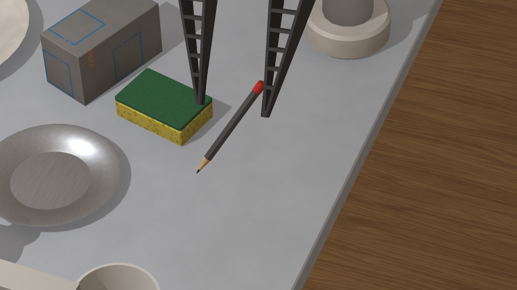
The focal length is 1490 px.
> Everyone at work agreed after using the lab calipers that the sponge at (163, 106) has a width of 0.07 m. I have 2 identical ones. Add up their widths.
0.14 m.
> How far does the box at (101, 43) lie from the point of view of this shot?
1.76 m.
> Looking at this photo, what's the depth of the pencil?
1.33 m.
